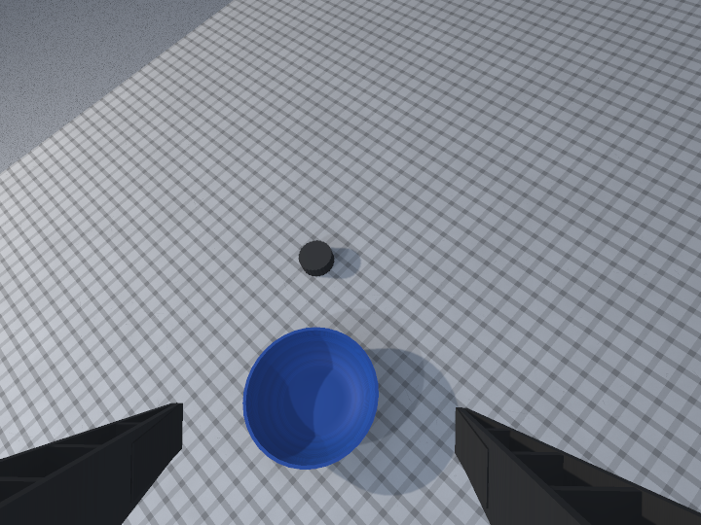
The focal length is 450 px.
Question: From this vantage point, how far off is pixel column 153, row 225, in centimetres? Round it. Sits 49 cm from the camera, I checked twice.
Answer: 49

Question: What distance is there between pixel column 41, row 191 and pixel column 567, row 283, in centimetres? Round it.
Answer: 59

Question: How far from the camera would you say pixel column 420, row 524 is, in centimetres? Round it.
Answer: 32

